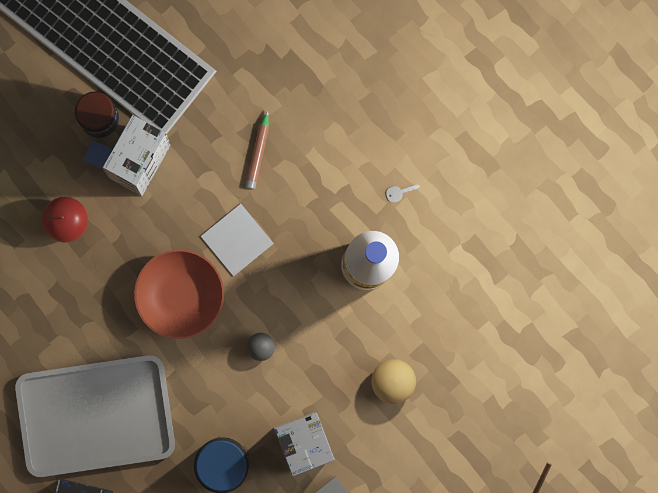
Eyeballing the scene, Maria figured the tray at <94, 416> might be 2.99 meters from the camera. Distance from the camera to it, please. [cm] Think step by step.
Actual span ≈ 22.4 cm
Edges: (21, 427), (168, 405)
Span in the image = √((168 - 21)² + (427 - 405)²) = 149 px
Focal length ≈ 2370 px
Distance = focal length × actual span / span in the image = 2370 × 22.4 / 149 = 356.3 cm
